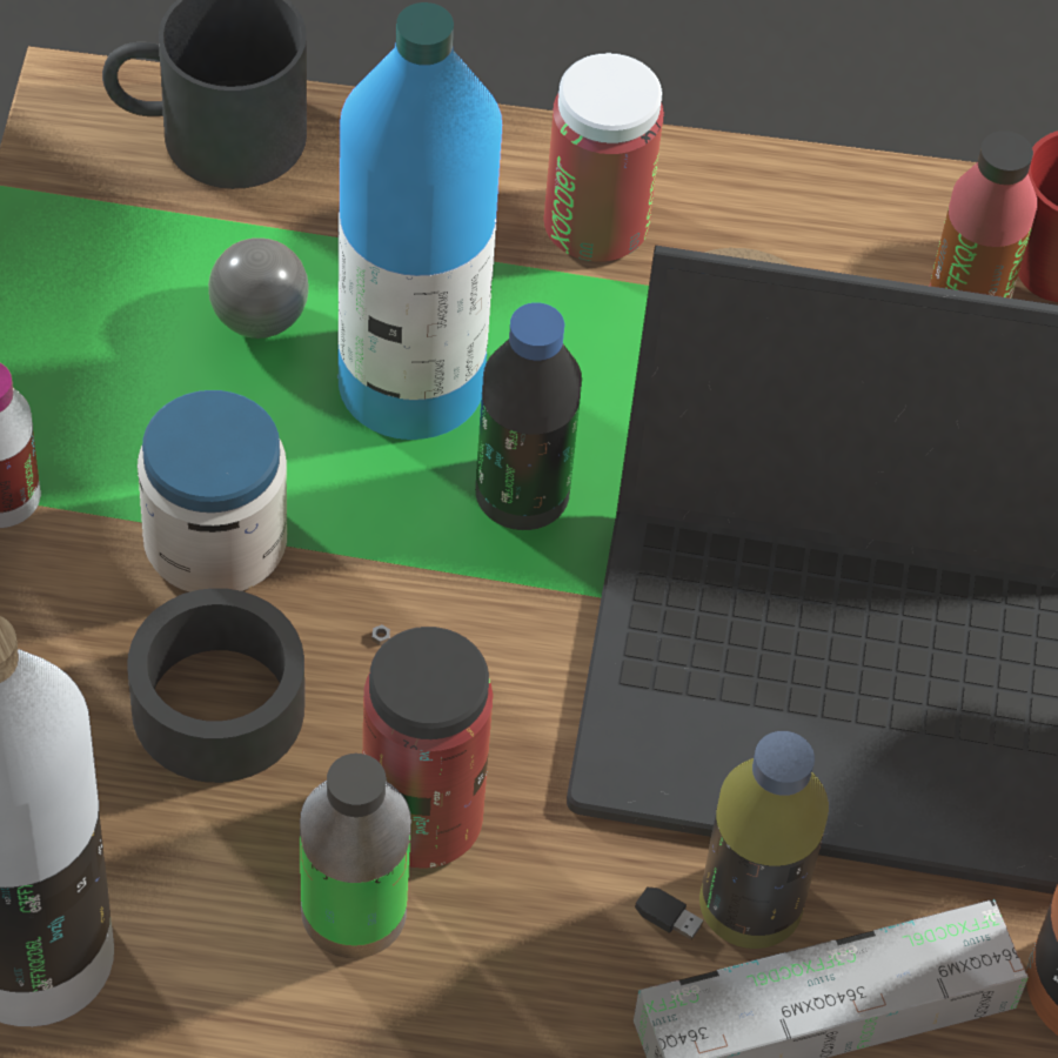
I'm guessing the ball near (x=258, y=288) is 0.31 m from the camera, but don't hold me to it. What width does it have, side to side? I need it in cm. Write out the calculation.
Distance ≈ 197.5 cm
Edges: (208, 288), (307, 288)
Size in pixels = 307 - 208 = 99 px
Focal length ≈ 3310 px
Real size = distance * size in pixels / focal length = 197.5 * 99 / 3310 = 5.9 cm
